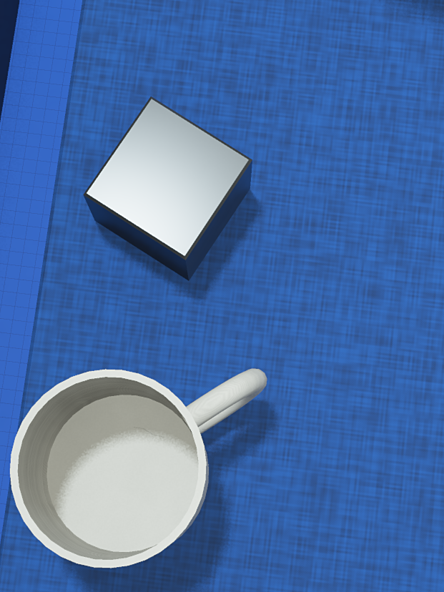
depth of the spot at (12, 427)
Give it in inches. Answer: 60.1
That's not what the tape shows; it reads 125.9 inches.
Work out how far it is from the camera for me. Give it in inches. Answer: 125.9
